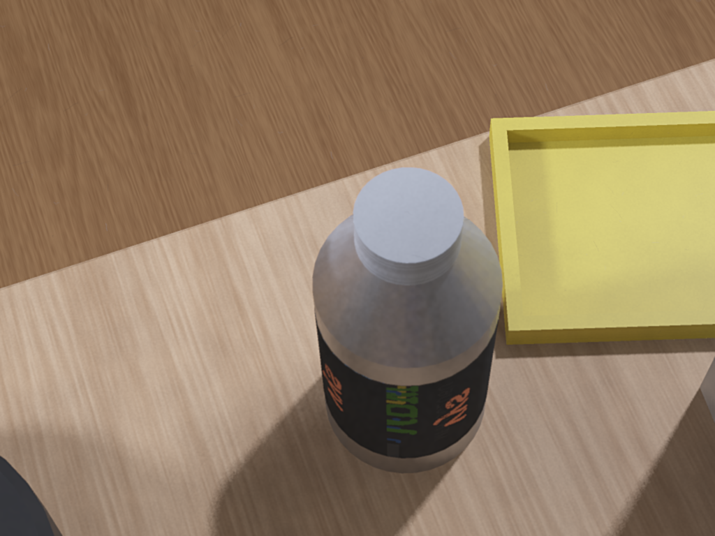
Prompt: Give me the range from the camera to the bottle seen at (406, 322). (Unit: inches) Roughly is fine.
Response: About 15 inches

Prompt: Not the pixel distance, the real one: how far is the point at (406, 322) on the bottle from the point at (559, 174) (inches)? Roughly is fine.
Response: About 6 inches

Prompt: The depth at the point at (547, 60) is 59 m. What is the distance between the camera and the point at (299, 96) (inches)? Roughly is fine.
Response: About 59 inches

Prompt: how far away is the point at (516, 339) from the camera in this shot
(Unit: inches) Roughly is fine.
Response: About 19 inches

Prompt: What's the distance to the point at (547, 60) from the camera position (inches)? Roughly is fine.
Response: Roughly 59 inches. The 59 m figure must have the wrong number or unit.

